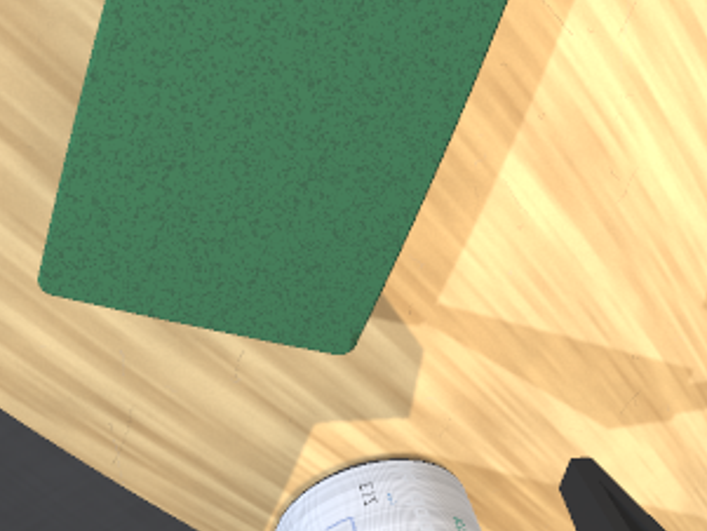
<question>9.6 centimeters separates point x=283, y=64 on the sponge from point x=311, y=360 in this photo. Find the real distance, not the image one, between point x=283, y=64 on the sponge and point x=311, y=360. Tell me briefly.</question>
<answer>I get 9.6 centimeters.</answer>
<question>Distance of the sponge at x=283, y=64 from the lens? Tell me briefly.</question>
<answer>That's 14.1 centimeters.</answer>
